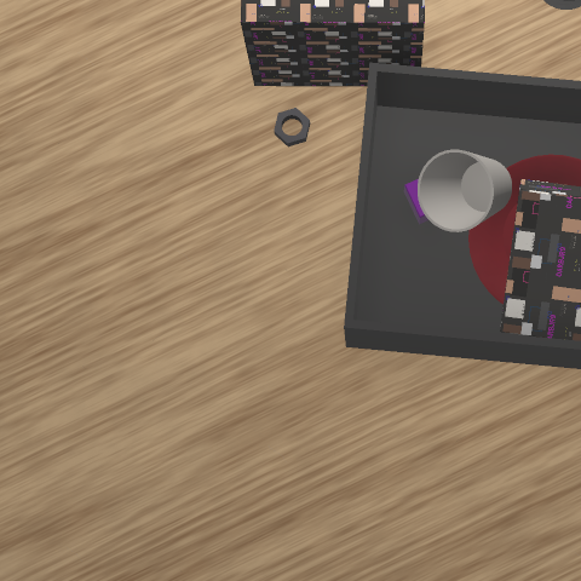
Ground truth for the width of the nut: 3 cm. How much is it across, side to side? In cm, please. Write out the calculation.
Real size ≈ 3.0 cm (as stated)
Answer: 3.0 cm
